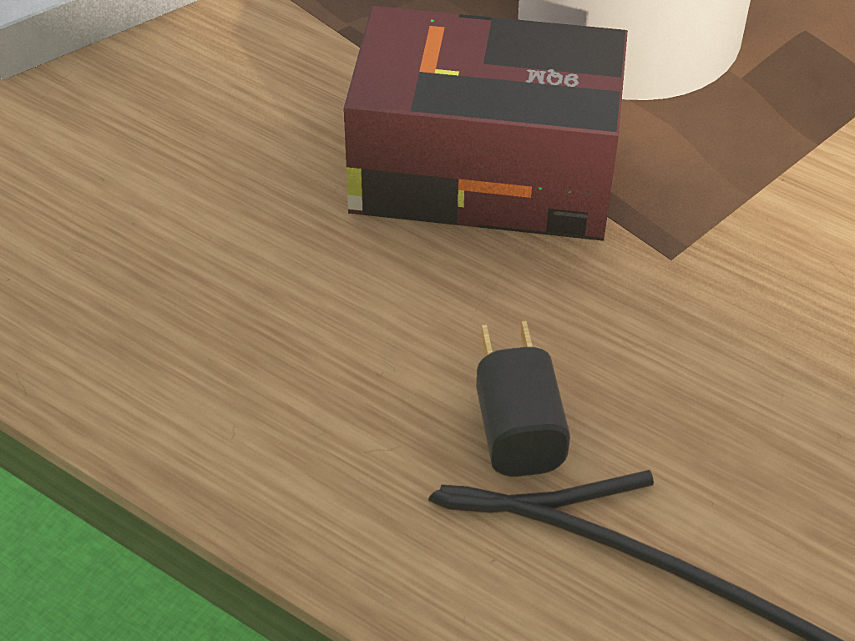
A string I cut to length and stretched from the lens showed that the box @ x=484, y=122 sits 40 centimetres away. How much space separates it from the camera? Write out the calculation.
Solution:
Distance = 40.0 cm (from the question)
No estimate is needed, so the answer is 40.0 cm.
